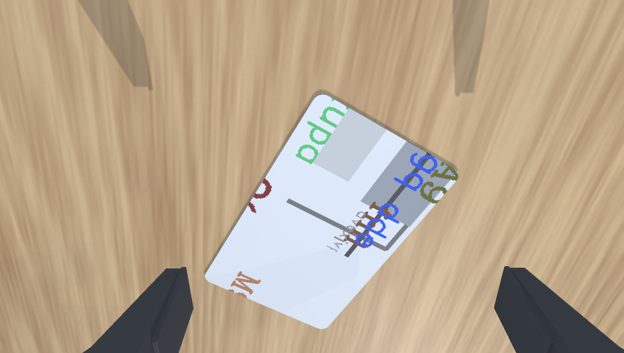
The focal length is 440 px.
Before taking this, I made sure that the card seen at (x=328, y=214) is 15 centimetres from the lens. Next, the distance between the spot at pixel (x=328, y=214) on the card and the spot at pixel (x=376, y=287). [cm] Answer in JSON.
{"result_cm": 3.9}
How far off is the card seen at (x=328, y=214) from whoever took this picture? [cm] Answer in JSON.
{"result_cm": 15}
